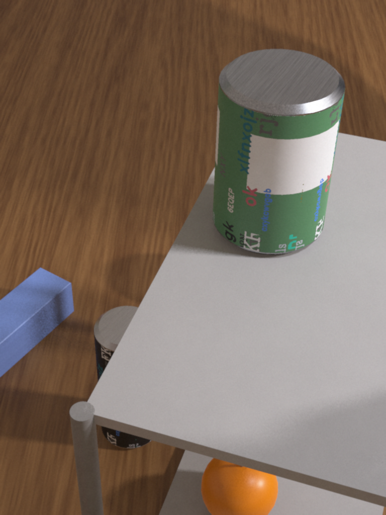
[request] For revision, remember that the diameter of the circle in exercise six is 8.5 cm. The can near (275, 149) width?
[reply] approximately 7.2 cm
